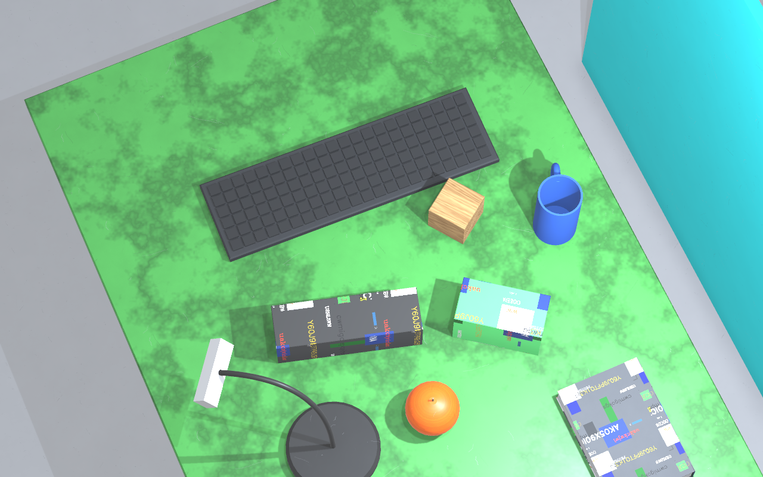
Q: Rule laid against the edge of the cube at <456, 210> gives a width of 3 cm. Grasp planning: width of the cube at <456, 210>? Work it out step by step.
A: Real span = 3.0 cm (as stated)
There's nothing to calculate: the width is 3.0 cm.
